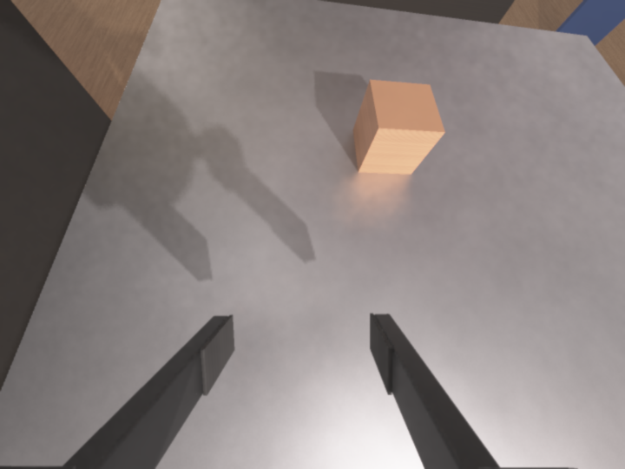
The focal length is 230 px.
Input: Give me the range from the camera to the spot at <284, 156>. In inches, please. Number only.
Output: 9
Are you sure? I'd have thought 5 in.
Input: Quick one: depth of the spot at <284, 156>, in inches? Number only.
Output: 9
